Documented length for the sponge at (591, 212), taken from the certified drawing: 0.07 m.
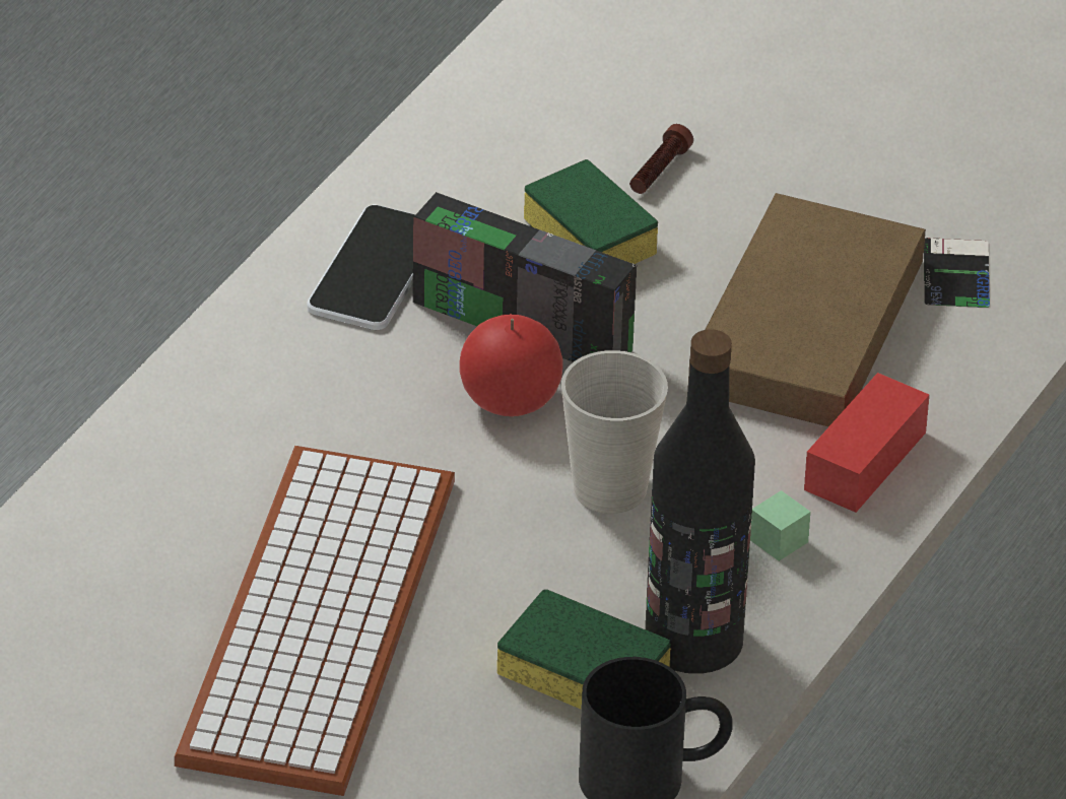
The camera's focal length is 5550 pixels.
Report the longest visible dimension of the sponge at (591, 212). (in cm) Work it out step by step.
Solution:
Actual span ≈ 7.0 cm (from the question)
Answer: 7.0 cm
